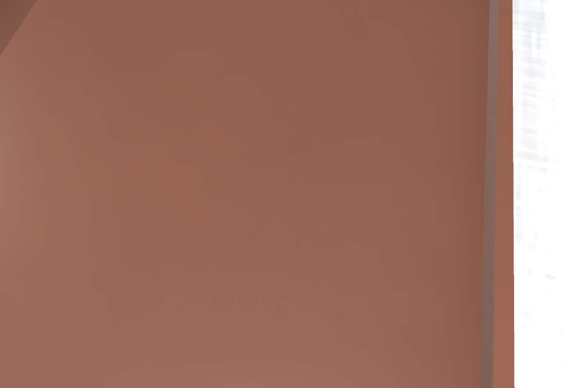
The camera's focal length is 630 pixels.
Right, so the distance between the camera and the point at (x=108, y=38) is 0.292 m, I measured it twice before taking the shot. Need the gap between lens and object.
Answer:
The stated value is 0.292 m.
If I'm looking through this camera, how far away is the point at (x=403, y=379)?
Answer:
It's 0.209 m away.
